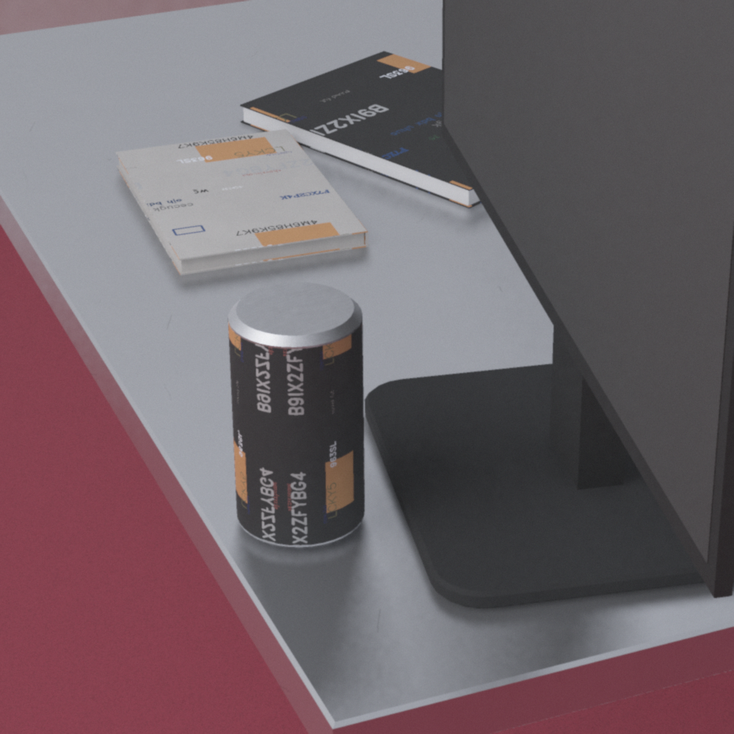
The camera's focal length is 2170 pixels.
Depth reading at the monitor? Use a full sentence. The z-distance from the camera to the monitor is 97.4 cm.
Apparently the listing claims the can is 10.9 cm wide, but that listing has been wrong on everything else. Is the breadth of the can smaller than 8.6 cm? yes
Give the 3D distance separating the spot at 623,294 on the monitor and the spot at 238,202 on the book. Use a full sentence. The distance from the spot at 623,294 on the monitor to the spot at 238,202 on the book is 52 cm.
